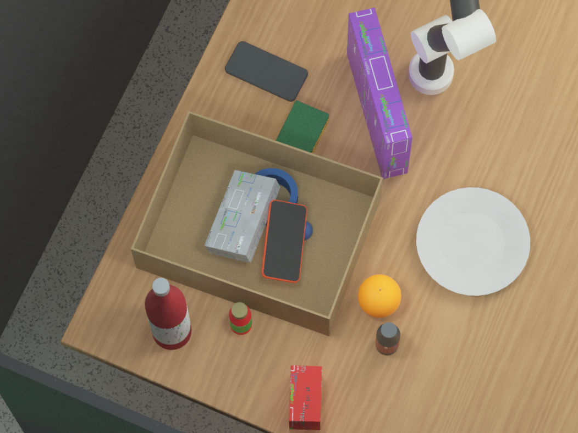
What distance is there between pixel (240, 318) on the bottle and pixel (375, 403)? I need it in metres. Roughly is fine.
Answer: 0.3m
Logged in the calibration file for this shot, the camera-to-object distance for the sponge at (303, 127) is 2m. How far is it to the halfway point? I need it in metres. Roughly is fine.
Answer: 1m
